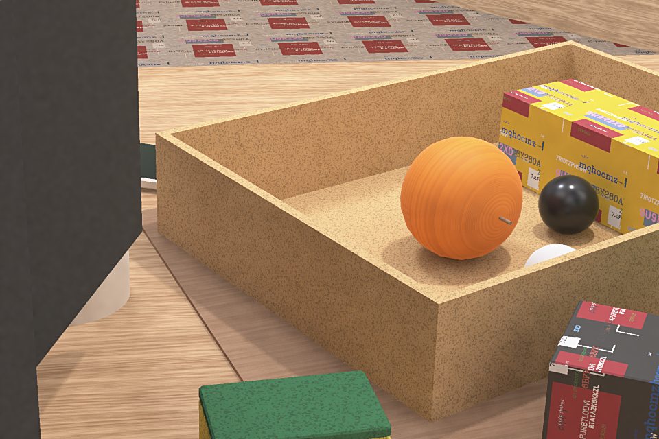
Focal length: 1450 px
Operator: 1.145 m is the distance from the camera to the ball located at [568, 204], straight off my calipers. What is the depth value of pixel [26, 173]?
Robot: around 0.77 m
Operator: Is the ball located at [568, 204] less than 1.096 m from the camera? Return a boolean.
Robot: false
